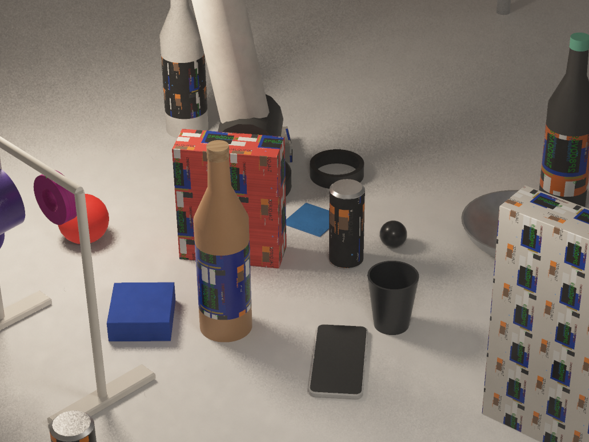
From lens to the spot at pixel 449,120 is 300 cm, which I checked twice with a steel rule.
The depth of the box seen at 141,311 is 237 cm.
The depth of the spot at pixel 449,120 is 300 cm.
